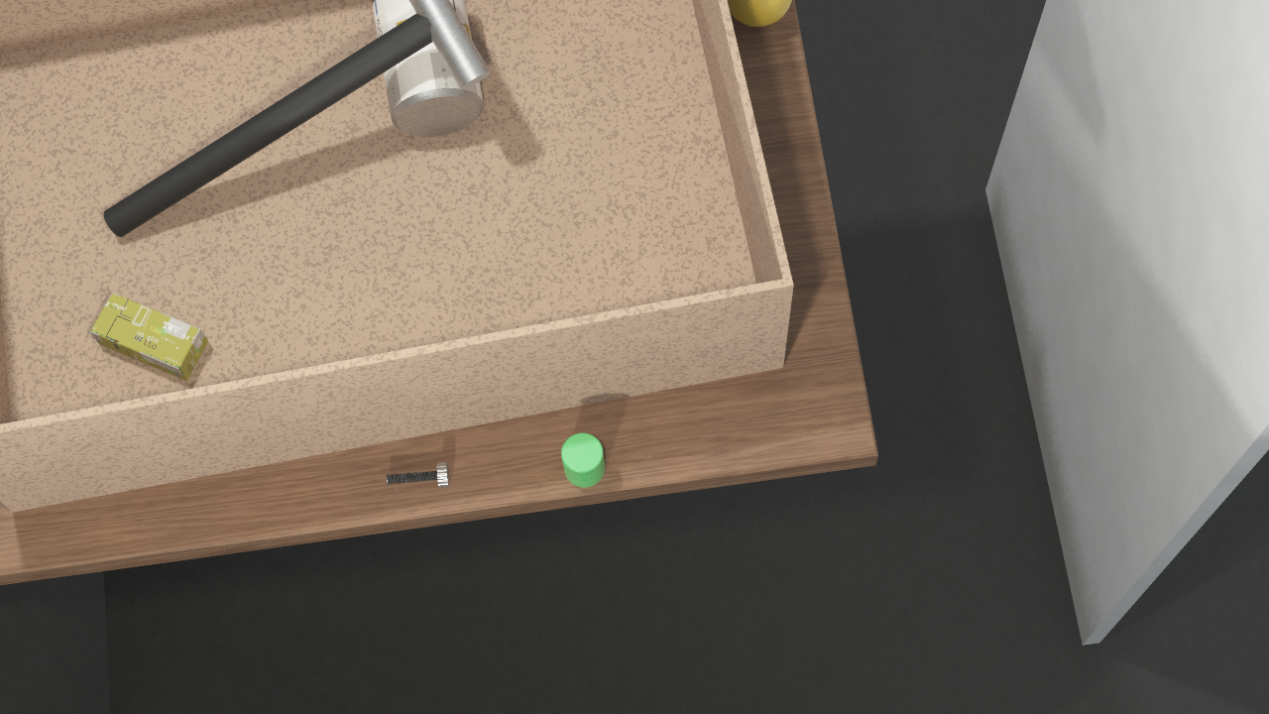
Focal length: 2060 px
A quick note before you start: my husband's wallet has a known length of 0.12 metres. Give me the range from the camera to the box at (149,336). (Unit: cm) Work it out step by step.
Actual size ~ 8.4 cm
Endpoints: (99, 315), (199, 357)
Size in the image = sqrt((199 - 99)**2 + (357 - 315)**2) = 108 px
Distance = focal length * actual size / size in the image = 2060 * 8.4 / 108 = 160.2 cm
